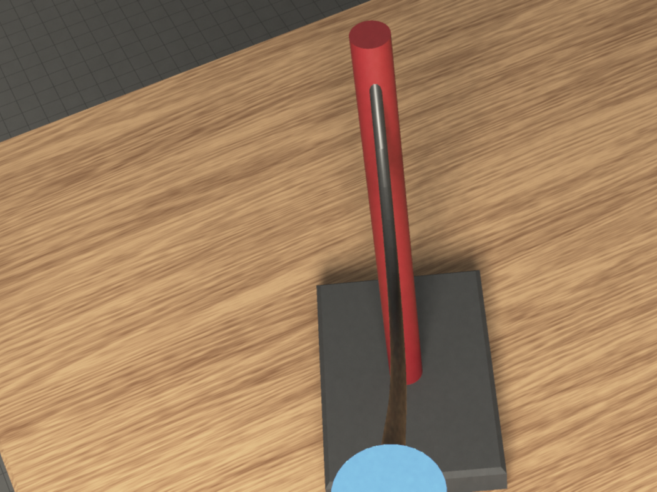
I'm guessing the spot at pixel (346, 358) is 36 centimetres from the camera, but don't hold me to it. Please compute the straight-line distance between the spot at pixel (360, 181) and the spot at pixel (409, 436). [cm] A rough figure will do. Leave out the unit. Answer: 15
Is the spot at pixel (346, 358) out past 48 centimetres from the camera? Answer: Yes.
